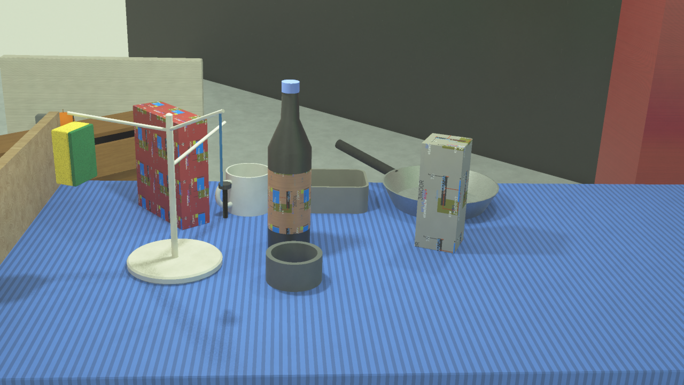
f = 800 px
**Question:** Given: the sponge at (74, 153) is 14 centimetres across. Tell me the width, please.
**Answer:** 14 centimetres

